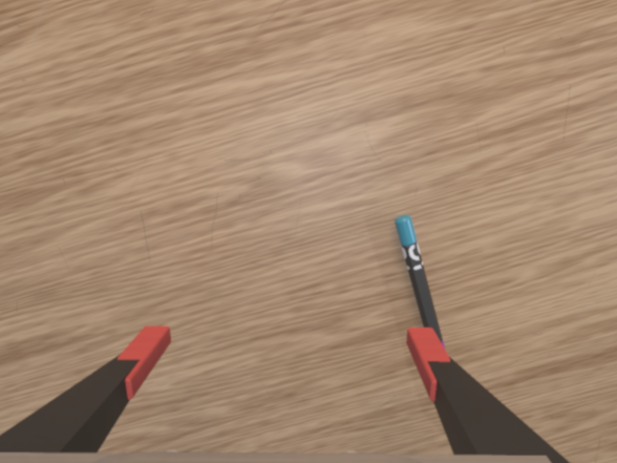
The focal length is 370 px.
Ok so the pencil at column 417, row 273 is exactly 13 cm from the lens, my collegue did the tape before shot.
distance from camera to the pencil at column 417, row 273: 13 cm
